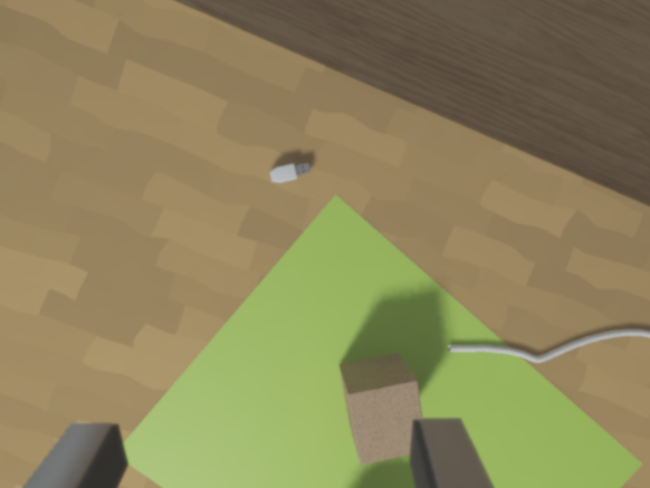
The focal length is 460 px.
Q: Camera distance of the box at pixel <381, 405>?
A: 35.5 cm or so.
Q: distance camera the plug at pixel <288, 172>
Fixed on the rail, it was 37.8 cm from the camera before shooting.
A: That's 37.8 cm.
